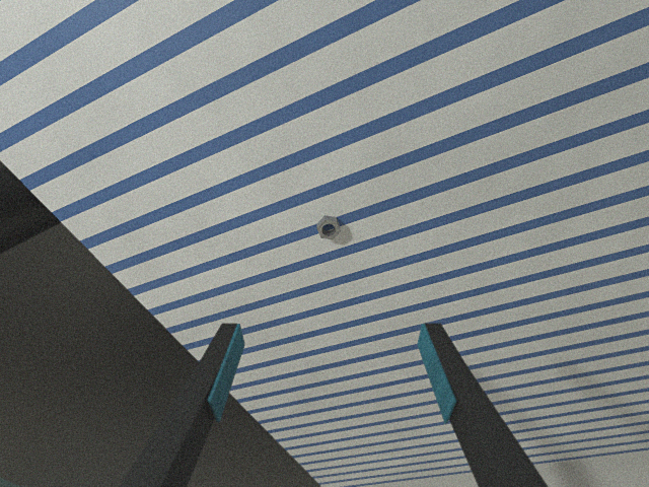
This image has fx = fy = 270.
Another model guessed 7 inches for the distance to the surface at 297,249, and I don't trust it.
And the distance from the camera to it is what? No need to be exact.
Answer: 9 inches
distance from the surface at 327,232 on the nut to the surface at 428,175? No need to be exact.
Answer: 3 inches
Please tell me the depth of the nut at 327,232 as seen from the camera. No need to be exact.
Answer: 8 inches
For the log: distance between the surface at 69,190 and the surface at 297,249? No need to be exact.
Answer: 7 inches
